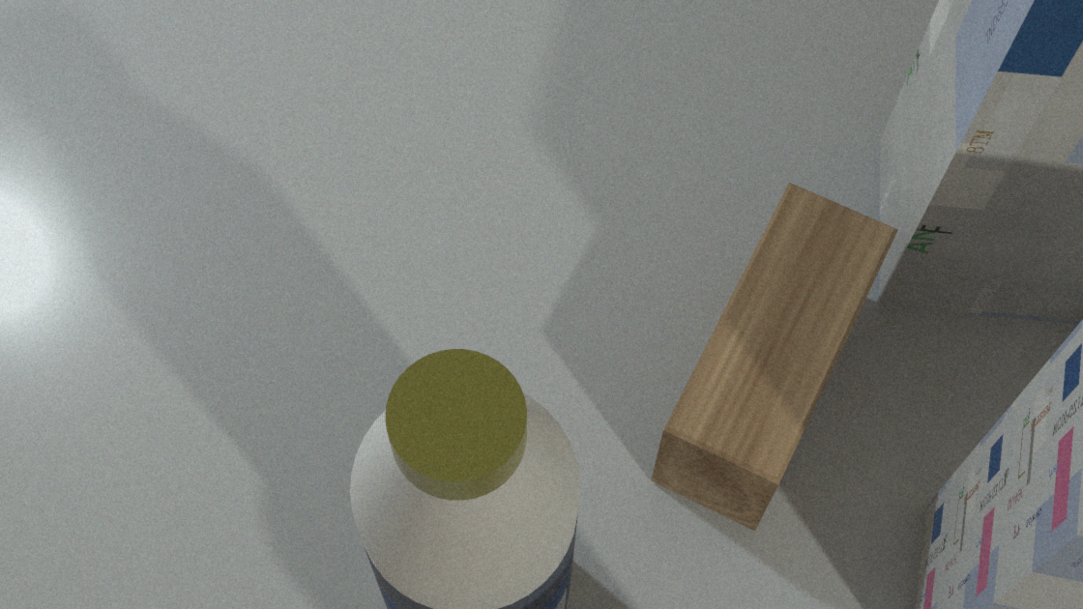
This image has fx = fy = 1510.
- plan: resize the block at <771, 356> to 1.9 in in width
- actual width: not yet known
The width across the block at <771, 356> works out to 1.4 in.
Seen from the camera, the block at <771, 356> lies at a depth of 17.4 in.
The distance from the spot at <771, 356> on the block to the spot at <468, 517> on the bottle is 5.6 in.
